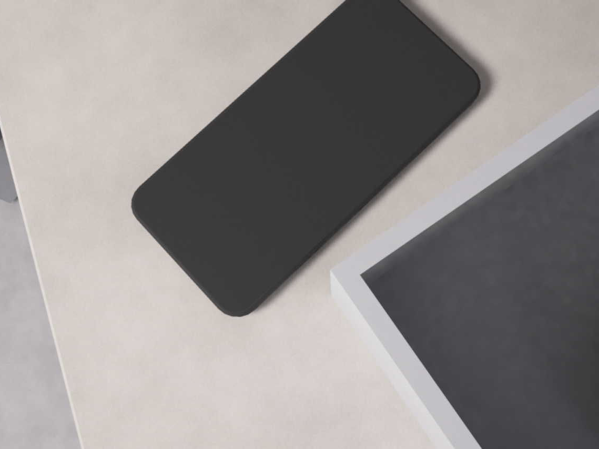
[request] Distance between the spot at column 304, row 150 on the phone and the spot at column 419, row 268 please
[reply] 7.3 cm
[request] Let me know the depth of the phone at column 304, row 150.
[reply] 28.3 cm
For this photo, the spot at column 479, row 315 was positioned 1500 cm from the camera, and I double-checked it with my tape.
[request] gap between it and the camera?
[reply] It looks closer to 27.2 cm, so I'd double-check that 1500 cm.
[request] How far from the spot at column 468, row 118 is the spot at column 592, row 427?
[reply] 14.4 cm
